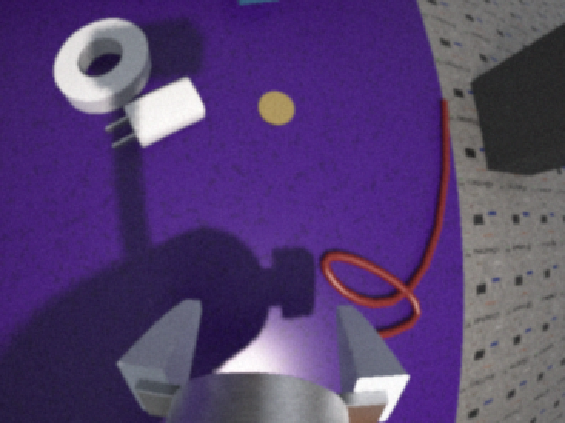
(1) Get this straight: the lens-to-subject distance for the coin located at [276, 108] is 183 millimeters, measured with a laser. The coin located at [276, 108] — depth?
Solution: 183 millimeters
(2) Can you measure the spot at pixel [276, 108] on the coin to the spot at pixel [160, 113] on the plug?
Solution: 66 millimeters
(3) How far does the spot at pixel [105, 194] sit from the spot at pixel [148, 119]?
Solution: 46 millimeters
